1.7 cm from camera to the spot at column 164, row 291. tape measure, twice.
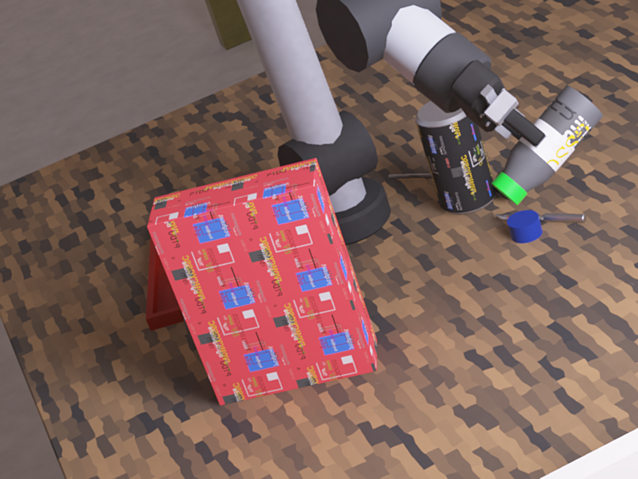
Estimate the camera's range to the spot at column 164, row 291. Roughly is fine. I think there's been a mix-up: it looks like 1.7 metres, not 1.7 cm.
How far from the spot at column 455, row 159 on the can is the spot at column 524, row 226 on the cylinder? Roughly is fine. It comes to 0.1 metres.
